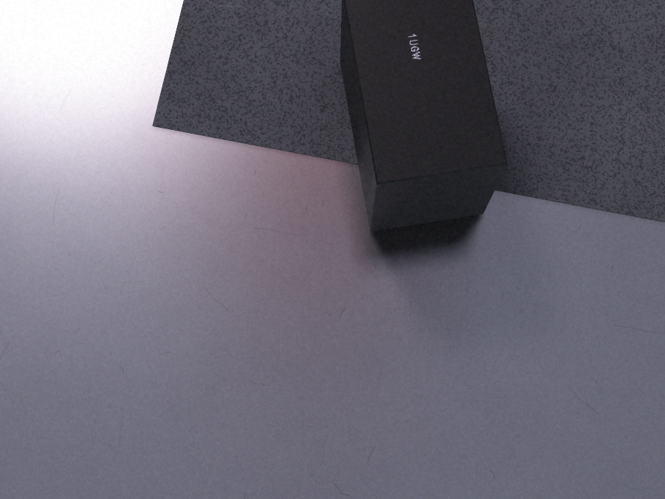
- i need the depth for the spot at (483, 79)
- roughly 53.8 centimetres
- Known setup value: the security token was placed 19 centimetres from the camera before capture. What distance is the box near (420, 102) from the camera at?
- roughly 53.5 centimetres
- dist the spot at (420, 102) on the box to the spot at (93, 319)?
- roughly 20.5 centimetres
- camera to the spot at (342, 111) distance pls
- roughly 62.7 centimetres
